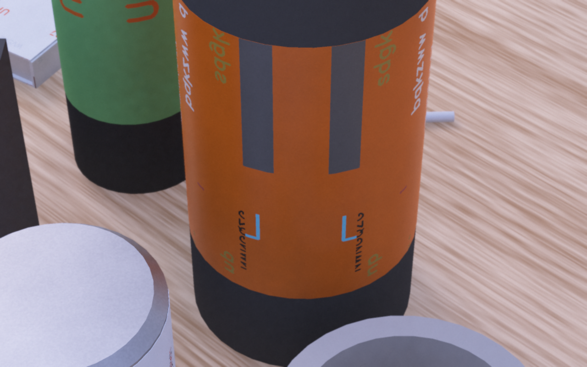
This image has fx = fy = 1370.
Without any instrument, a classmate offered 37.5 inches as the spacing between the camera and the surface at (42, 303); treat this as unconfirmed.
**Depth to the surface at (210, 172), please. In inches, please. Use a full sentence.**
The depth of the surface at (210, 172) is 18.8 inches.

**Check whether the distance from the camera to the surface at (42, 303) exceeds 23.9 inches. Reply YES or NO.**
NO

